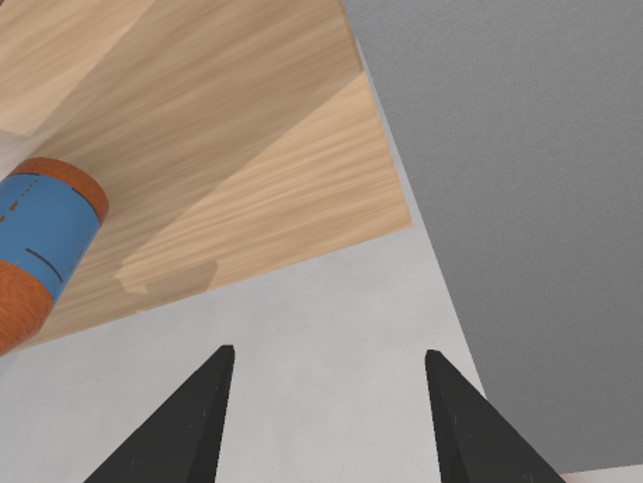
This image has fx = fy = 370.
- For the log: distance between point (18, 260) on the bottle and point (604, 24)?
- 109.2 cm.
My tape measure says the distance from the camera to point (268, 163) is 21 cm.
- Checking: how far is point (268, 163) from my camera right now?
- 21 cm.
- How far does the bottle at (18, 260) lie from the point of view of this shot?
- 15.8 cm.
